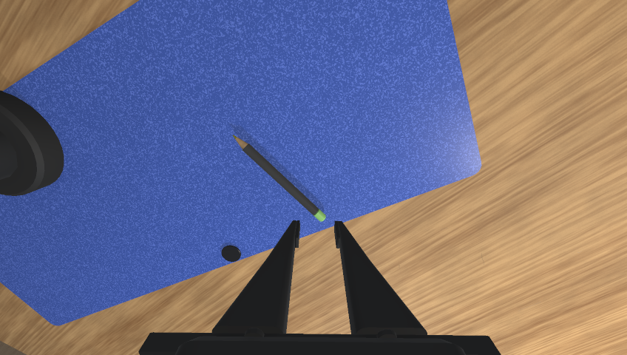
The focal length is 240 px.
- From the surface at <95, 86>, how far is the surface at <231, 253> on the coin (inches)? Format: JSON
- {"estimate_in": 7.3}
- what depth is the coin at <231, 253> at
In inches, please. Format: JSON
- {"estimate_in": 10}
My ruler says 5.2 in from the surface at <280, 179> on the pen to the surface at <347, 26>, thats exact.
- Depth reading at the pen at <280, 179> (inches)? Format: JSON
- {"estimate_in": 8.6}
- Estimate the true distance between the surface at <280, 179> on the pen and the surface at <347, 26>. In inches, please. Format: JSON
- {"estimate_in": 5.2}
